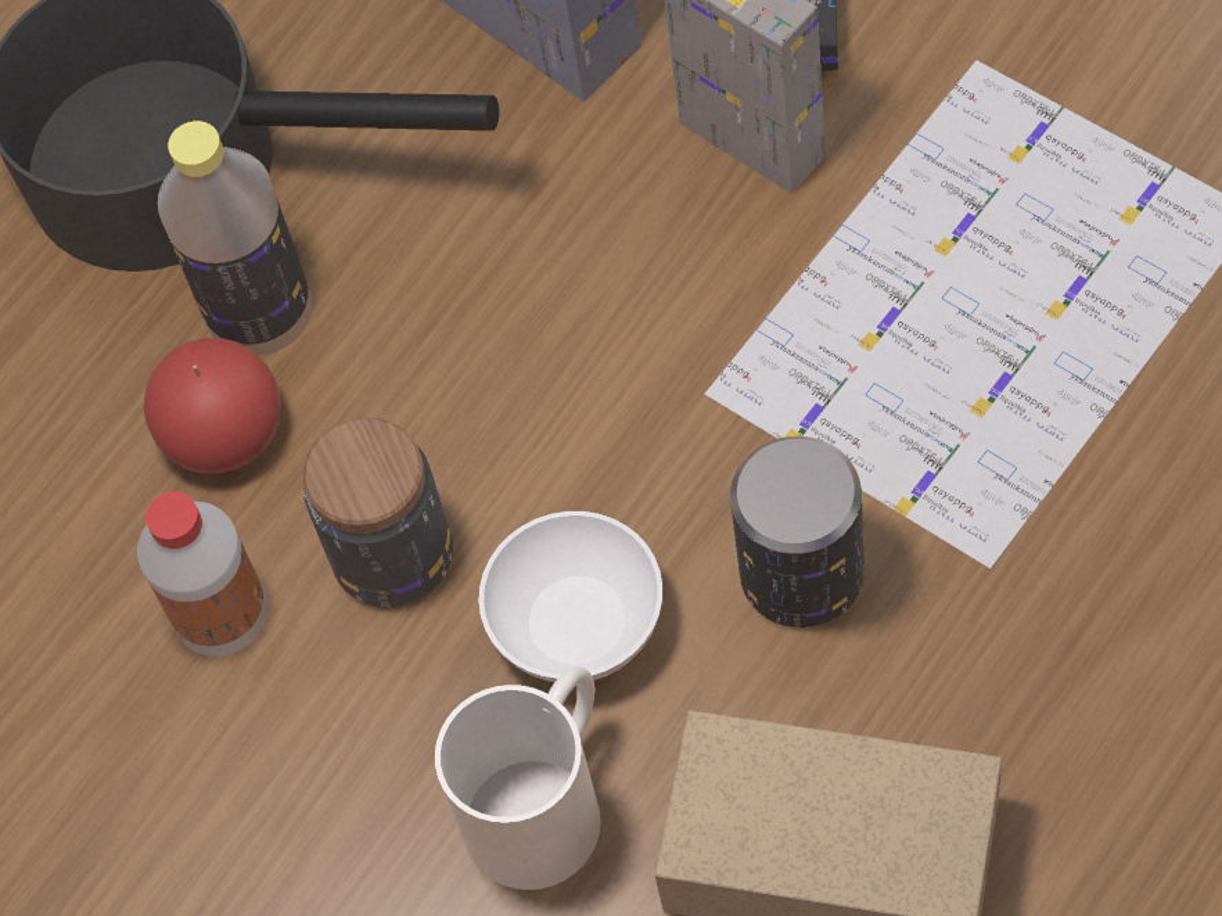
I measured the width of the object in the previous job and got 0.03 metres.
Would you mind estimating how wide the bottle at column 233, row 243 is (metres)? 0.07
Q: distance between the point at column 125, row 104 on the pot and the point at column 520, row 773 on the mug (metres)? 0.56
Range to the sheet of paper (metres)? 1.81
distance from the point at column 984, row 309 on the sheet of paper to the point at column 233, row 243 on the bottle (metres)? 0.46
